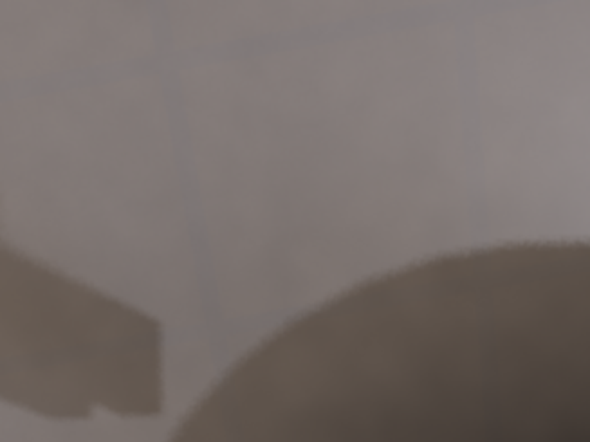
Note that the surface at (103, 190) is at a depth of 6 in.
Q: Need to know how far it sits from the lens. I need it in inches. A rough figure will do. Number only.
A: 6
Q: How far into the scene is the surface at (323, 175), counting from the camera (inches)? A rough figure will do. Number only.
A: 6
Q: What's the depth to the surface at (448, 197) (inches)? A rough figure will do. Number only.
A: 6
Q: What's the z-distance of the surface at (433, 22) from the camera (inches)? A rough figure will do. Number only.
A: 6
